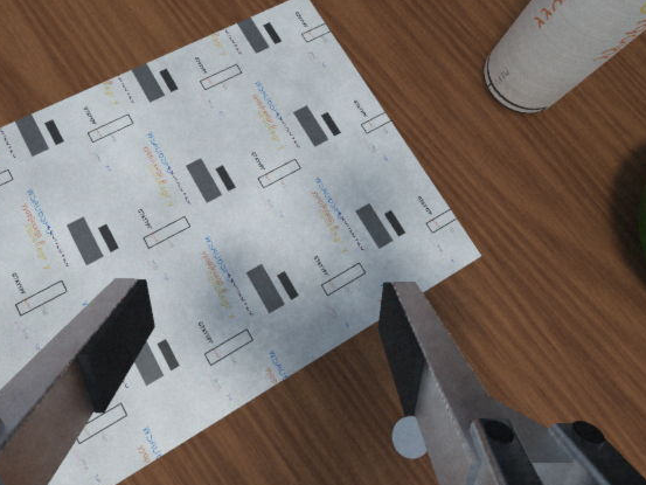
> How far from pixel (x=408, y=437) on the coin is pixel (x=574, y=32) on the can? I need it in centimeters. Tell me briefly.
Close to 22.1 centimeters.
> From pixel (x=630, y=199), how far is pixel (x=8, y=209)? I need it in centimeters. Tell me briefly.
37.8 centimeters
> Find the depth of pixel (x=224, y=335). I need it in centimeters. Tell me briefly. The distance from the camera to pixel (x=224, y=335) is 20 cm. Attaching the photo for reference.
You said it's 20 centimeters.
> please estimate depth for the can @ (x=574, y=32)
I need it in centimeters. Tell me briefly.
The camera is 19 centimeters from the can @ (x=574, y=32).
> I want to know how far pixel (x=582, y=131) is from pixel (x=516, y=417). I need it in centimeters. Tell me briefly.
25.3 centimeters
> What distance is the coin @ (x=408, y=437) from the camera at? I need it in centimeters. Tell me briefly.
19.8 centimeters.
